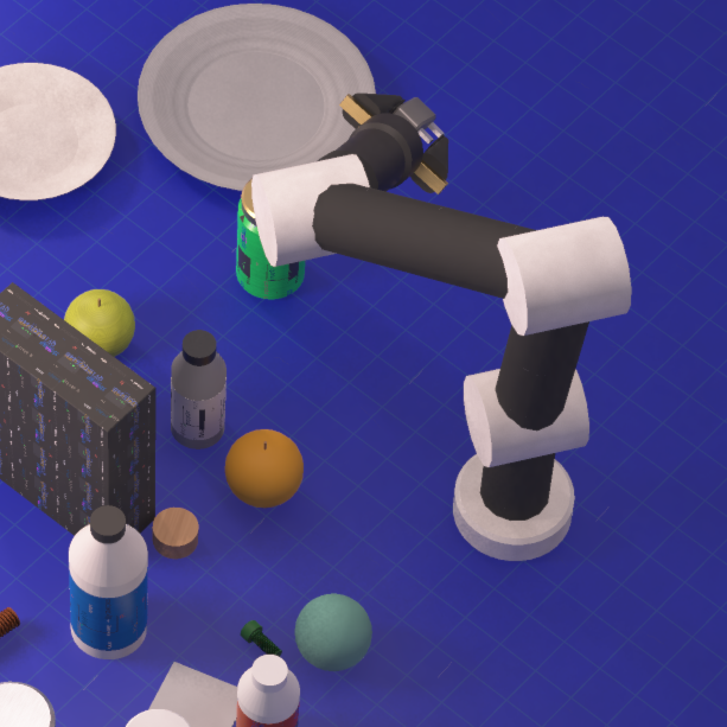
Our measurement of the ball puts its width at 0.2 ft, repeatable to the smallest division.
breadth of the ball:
0.2 ft
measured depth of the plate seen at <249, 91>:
12.2 ft
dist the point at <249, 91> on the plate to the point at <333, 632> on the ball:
2 ft
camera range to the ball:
10.9 ft
